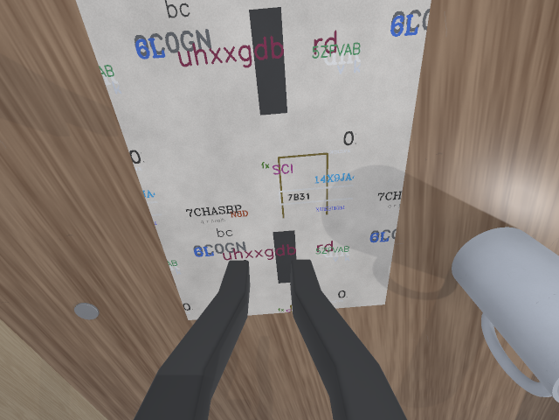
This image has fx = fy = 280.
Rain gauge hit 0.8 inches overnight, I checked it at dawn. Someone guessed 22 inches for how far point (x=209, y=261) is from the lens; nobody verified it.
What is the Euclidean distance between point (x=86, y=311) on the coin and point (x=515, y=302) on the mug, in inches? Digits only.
14.9

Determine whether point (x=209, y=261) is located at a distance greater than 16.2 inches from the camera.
nope

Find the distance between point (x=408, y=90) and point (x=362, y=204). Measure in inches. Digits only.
3.6

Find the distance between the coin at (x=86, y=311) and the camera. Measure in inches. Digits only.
11.1

